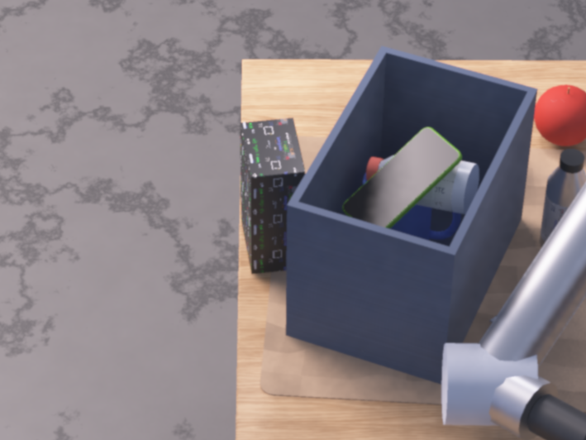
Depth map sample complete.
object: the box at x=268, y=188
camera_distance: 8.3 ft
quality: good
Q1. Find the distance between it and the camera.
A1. 8.3 ft

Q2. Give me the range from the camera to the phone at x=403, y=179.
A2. about 8.2 ft

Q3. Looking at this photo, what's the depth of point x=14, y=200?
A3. about 12.2 ft

